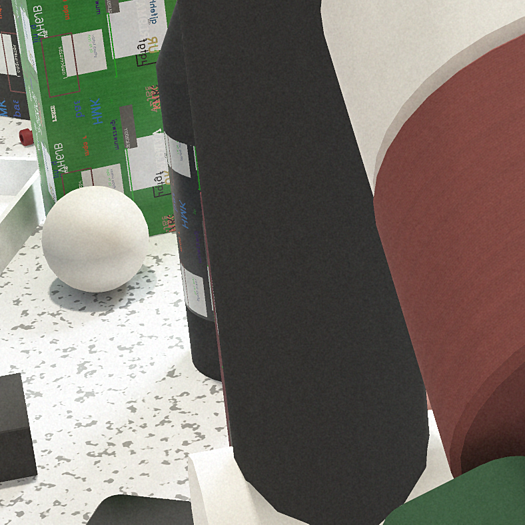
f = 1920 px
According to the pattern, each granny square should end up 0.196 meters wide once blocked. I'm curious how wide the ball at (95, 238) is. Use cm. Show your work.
Distance from the camera ≈ 119.2 cm
Opposite edges: (57, 276), (133, 201)
Span in pixels = √((133 − 57)² + (276 − 201)²) = 107 px
True span = distance from the camera × span in pixels ÷ focal length = 119.2 × 107 ÷ 1920 = 6.6 cm
